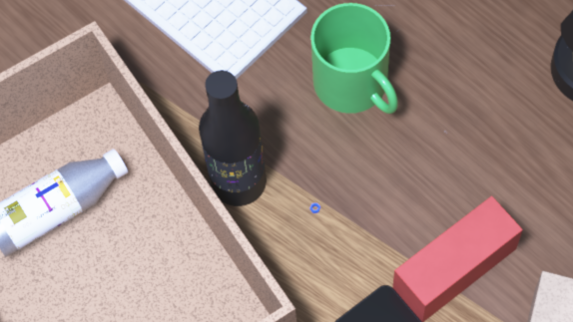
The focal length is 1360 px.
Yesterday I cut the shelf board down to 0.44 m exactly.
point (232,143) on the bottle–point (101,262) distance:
0.22 m
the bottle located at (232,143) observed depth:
1.34 m
